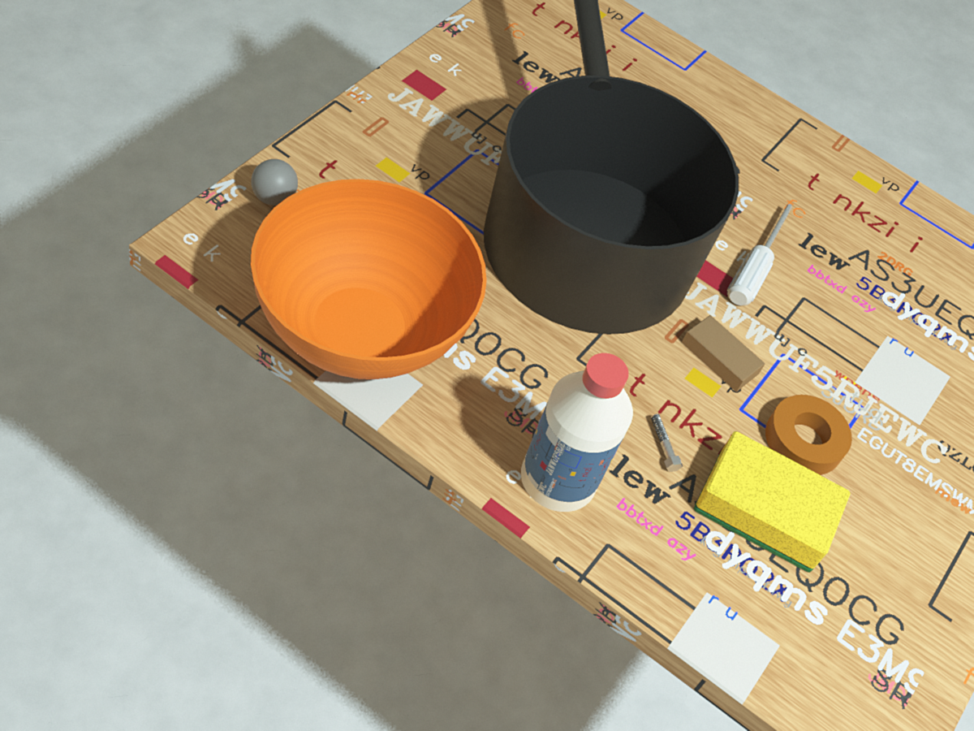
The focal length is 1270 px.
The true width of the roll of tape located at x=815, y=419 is 6.7 cm.
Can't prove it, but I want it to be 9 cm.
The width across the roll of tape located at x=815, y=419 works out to 6.7 cm.
